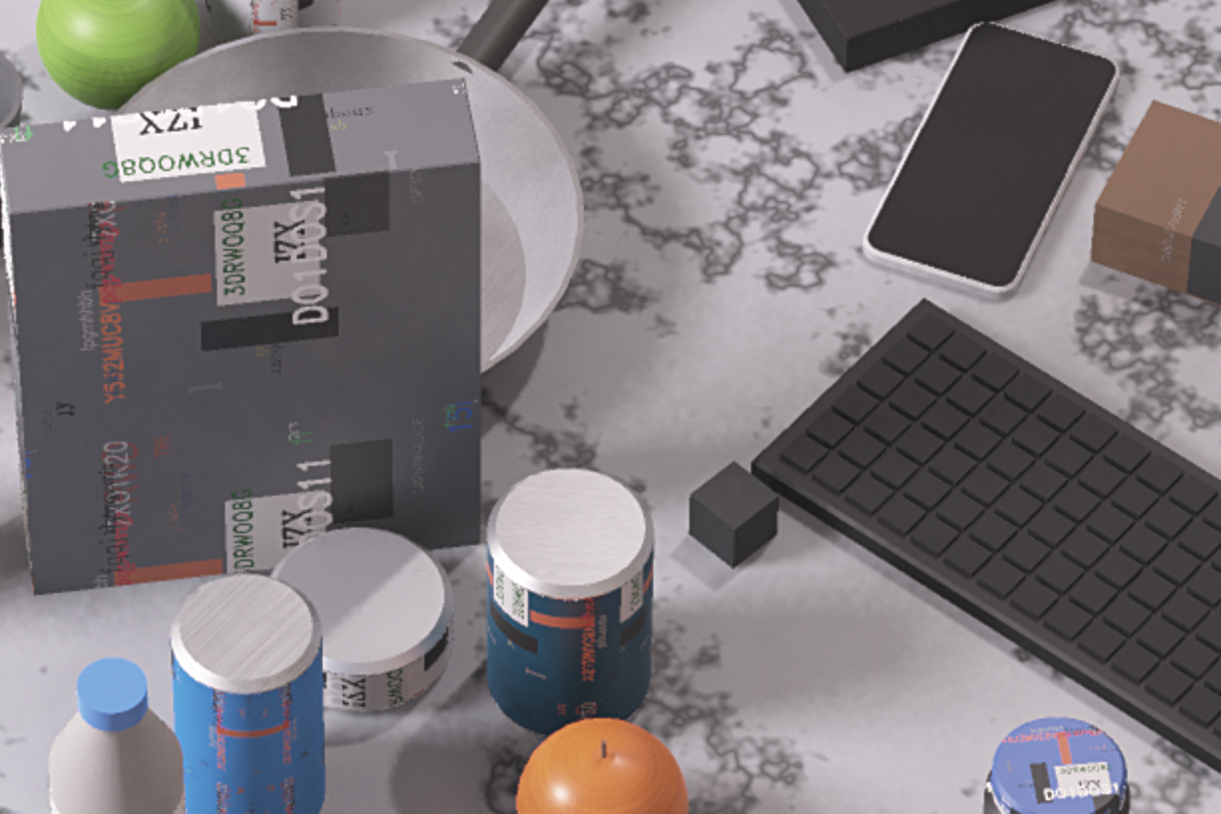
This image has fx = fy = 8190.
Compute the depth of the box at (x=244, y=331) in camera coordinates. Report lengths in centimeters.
362
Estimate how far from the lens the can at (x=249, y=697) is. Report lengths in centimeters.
355
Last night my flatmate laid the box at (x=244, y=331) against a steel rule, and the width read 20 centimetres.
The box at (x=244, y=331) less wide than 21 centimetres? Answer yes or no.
Yes.
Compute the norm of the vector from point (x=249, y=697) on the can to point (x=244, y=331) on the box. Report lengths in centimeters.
16
